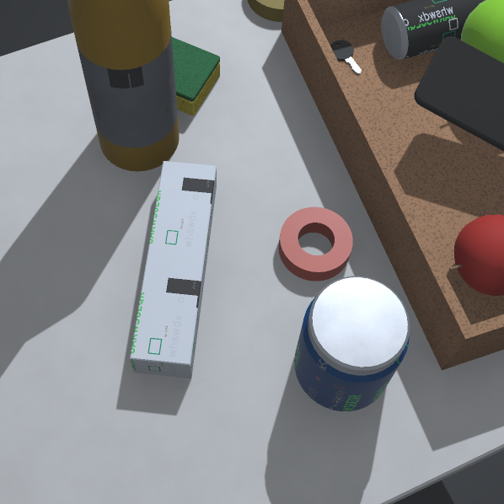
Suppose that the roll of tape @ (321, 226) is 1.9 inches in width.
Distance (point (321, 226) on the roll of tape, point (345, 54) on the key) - 6.3 inches
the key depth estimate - 25.5 inches
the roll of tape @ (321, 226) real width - 1.9 inches
